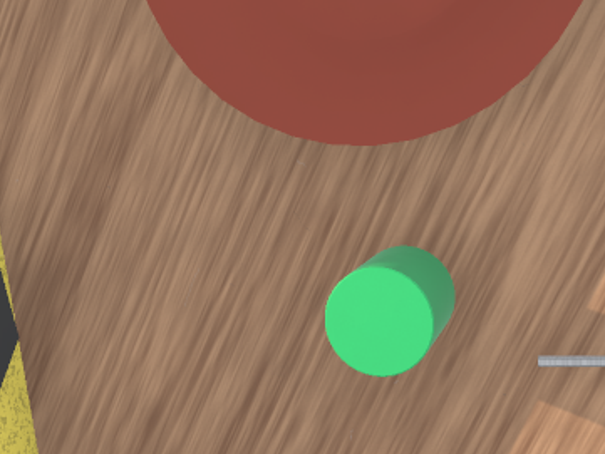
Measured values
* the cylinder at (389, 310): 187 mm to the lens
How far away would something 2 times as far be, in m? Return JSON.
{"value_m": 0.374}
